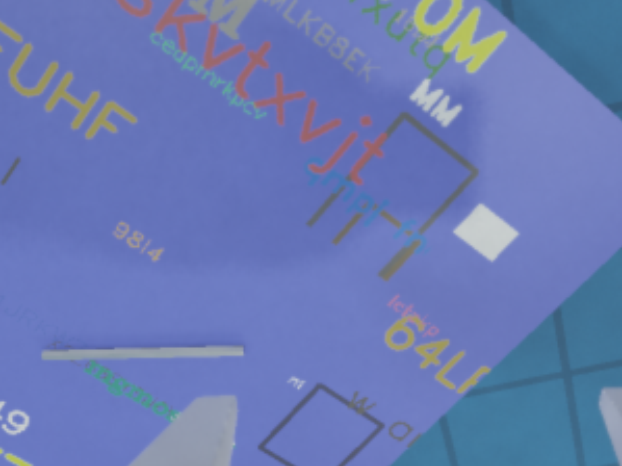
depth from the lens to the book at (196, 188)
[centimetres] 18
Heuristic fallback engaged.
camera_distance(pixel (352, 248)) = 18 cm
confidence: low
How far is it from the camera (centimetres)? 18.4
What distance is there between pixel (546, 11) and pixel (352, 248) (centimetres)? 8
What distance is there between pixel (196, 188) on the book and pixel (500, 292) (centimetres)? 8.5
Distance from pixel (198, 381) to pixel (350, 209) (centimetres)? 6.9
